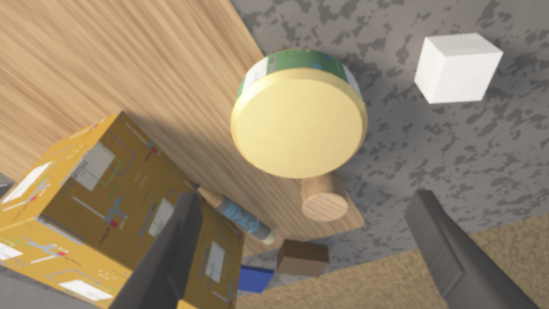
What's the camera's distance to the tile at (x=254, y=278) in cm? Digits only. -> 38.1
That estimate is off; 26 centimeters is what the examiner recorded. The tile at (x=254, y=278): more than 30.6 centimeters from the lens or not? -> No.
